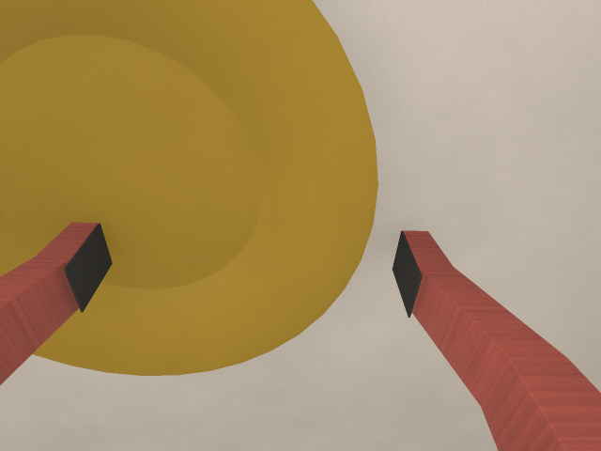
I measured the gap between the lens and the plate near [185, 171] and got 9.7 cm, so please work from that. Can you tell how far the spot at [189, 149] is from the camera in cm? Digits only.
9.4
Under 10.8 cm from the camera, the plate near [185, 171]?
Yes
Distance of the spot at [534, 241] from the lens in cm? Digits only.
11.6
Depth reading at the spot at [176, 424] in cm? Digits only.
16.6
